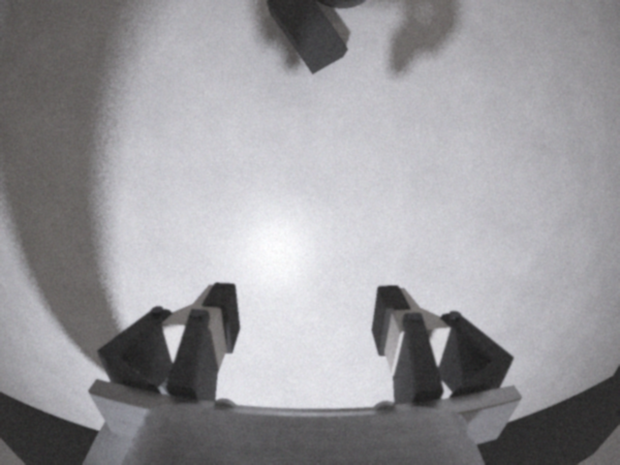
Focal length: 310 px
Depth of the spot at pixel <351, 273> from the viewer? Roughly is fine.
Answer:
Seen from the camera, the spot at pixel <351, 273> lies at a depth of 32 centimetres.
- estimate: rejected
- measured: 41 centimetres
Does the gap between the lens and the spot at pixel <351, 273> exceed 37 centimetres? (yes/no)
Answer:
Yes.
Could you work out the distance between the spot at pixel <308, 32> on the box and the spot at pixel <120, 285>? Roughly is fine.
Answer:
The direct distance between the spot at pixel <308, 32> on the box and the spot at pixel <120, 285> works out to 44 centimetres.
